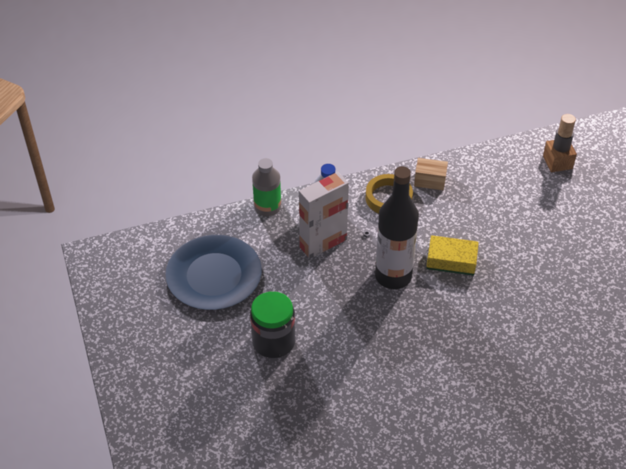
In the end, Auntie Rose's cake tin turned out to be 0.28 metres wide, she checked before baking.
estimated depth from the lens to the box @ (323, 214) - 2.13 metres
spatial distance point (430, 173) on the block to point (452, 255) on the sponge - 0.22 metres
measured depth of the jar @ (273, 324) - 1.96 metres
